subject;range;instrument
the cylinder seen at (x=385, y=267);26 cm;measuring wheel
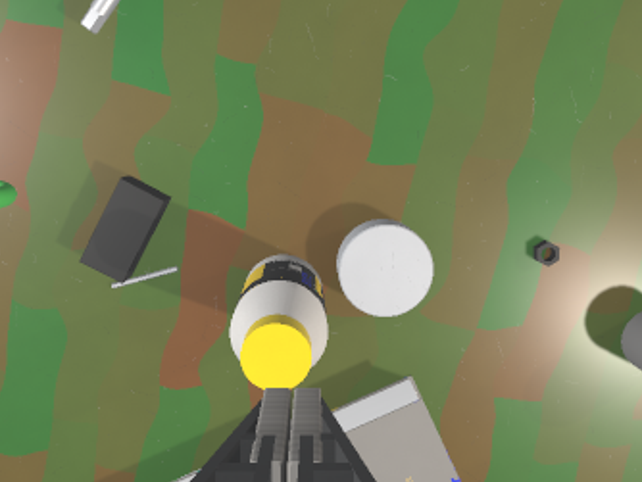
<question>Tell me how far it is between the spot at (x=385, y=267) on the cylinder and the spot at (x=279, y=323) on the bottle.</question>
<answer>7.6 cm.</answer>
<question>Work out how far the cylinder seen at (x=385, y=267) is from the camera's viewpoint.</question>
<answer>26 cm.</answer>
